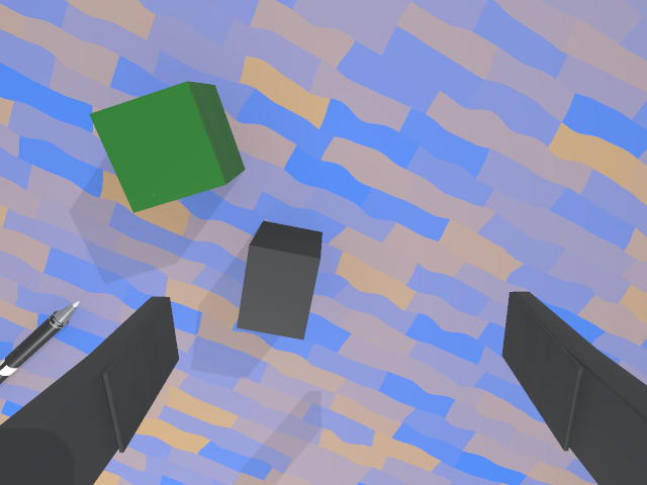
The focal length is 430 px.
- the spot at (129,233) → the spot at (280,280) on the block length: 7.2 centimetres
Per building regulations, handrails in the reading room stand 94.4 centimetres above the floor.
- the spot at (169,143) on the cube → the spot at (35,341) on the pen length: 11.6 centimetres
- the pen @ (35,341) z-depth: 18.4 centimetres
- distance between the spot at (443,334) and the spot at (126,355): 13.4 centimetres
